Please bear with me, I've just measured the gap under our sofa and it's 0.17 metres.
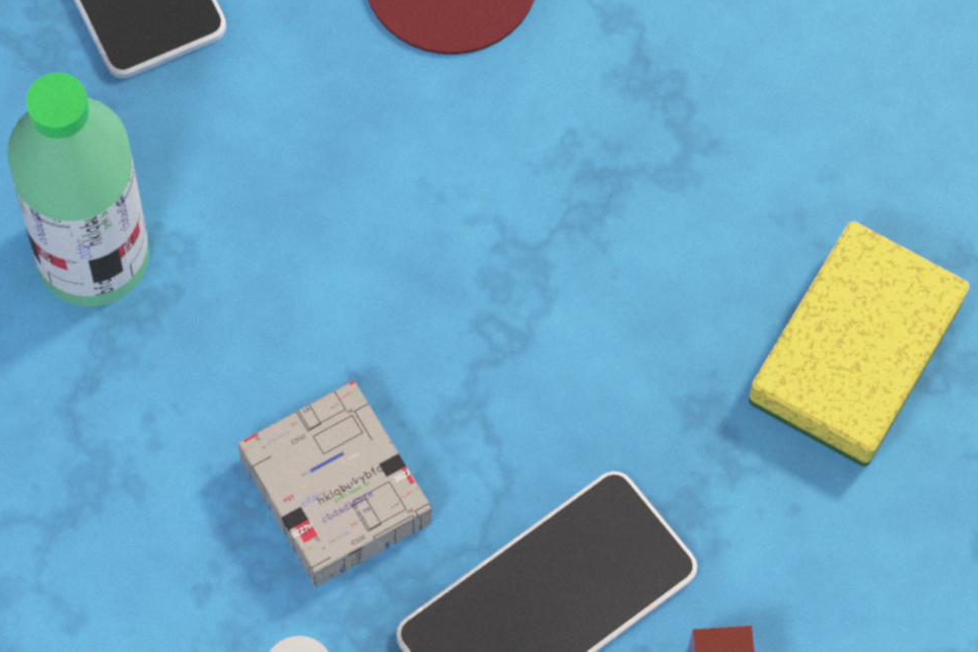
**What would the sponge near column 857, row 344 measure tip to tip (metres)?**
0.12

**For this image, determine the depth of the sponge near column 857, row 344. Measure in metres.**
1.79

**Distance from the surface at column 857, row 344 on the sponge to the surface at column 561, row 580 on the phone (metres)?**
0.2

